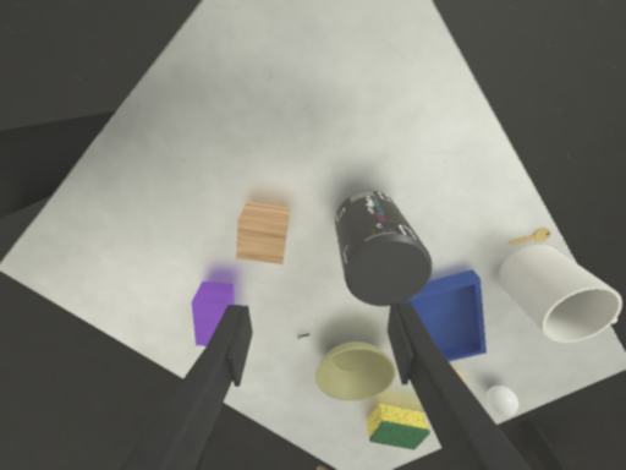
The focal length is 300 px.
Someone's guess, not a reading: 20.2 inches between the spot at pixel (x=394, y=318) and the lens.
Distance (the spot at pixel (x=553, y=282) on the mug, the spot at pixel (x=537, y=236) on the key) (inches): 2.6
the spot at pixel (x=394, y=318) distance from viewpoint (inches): 4.5
